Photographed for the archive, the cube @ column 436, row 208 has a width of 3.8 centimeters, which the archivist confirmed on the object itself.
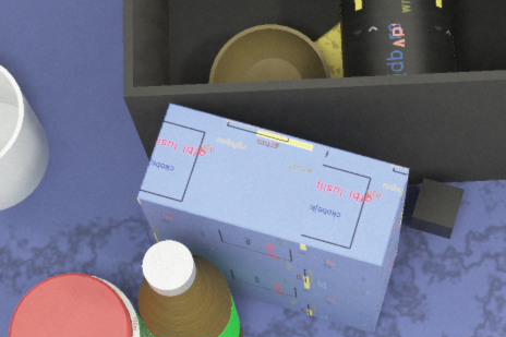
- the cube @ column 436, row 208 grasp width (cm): 3.8
